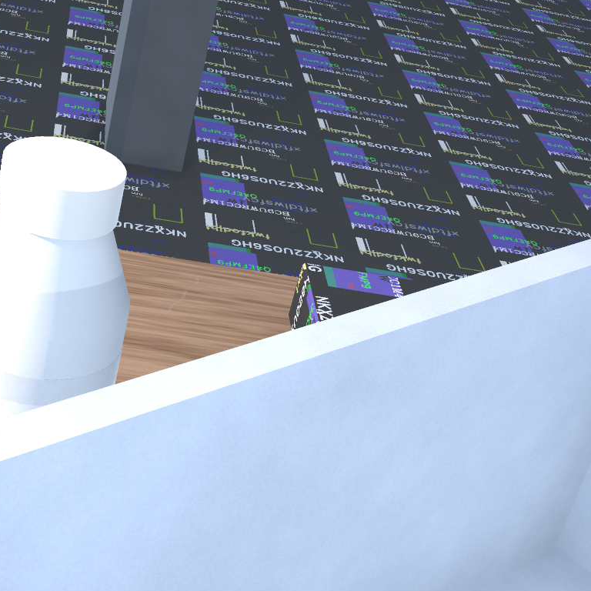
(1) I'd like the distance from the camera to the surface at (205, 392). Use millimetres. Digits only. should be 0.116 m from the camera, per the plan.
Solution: 238
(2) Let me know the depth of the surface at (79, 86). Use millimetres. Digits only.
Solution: 2457
